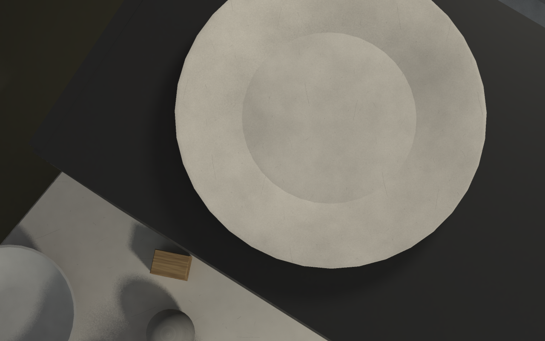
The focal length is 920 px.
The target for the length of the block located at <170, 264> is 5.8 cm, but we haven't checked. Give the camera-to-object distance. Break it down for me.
Physical span ≈ 4.5 cm
Edges: (152, 261), (189, 268)
Span in pixels = √((189 - 152)² + (268 - 261)²) = 38 px
Distance from the camera = focal length · physical span / span in pixels = 920 · 4.5 / 38 = 108.9 cm
